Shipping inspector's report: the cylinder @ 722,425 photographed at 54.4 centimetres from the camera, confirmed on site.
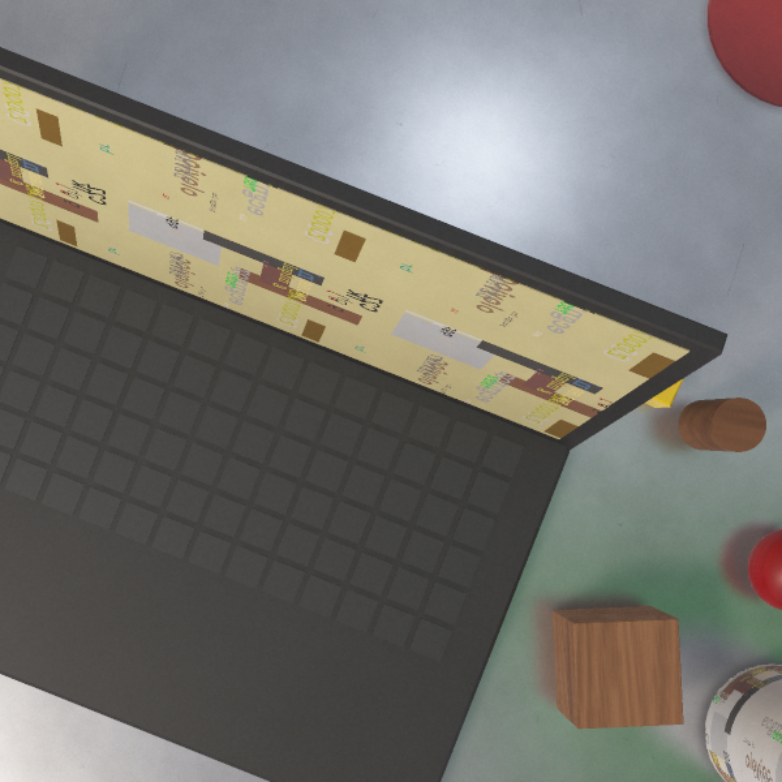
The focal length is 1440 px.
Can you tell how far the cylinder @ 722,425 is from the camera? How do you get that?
Depth ≈ 54.4 cm (given)
So the depth is 54.4 cm.
